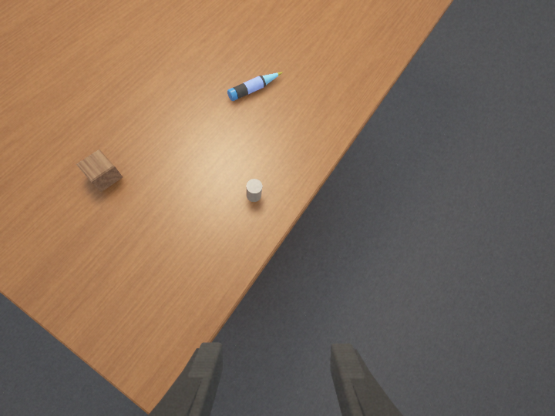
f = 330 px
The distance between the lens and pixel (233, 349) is 36 in.
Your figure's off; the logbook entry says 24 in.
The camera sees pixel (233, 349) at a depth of 24 in.
